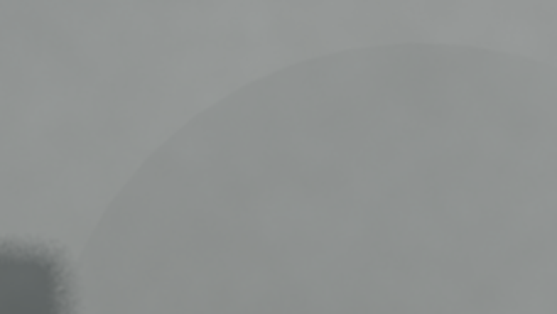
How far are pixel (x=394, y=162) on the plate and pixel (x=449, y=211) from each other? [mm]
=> about 16 millimeters
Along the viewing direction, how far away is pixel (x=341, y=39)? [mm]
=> about 168 millimeters
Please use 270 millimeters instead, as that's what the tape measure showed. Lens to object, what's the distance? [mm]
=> 270 millimeters
